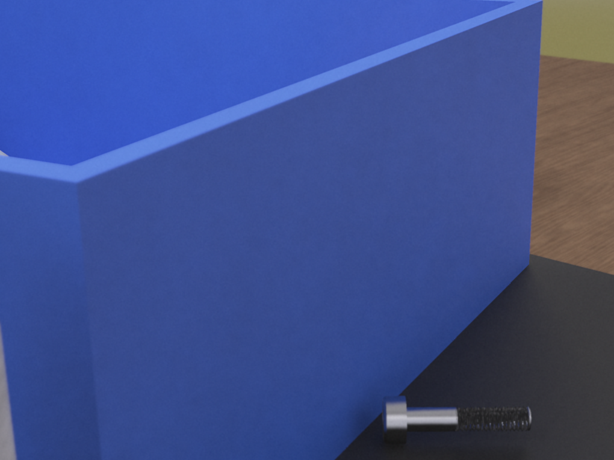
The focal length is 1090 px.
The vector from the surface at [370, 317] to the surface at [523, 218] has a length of 15.6 cm.
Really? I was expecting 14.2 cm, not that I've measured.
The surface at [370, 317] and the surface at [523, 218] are 15.6 cm apart.
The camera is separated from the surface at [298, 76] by 52.2 cm.
